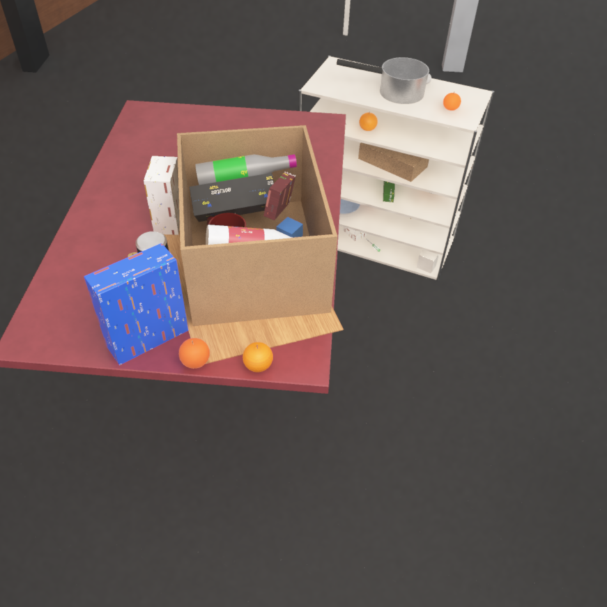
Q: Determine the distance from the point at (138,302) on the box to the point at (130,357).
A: 0.143 metres
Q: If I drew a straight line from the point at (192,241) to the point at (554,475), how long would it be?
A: 1.446 metres
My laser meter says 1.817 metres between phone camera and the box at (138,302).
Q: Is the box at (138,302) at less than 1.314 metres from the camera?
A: No
